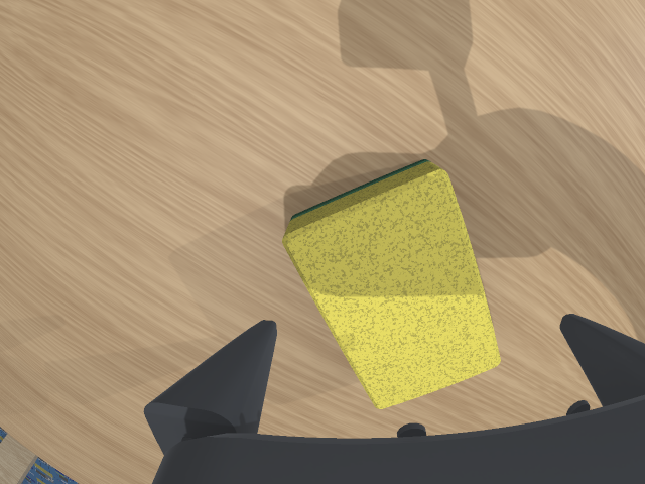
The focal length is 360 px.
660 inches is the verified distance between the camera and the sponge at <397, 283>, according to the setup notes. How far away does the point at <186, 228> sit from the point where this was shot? 6.5 inches.
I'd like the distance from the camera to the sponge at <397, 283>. That 660 inches doesn't fit this picture. I'd estimate 5.5 inches.
